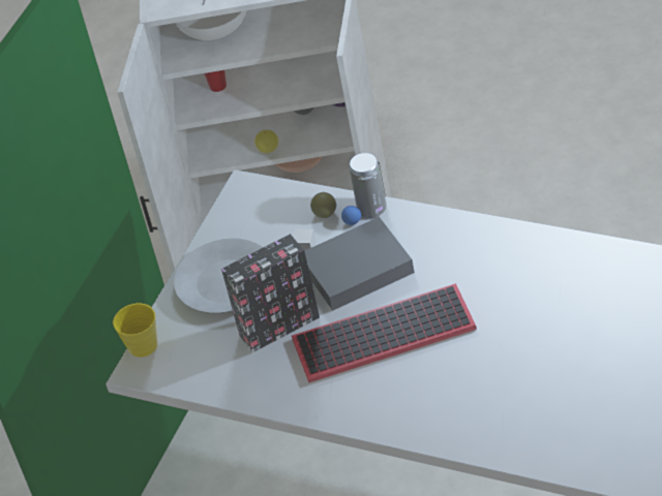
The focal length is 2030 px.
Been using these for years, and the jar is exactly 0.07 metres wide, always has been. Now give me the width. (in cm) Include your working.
Physical size ~ 7.0 cm (from the question)
There's nothing to calculate: the width is 7.0 cm.
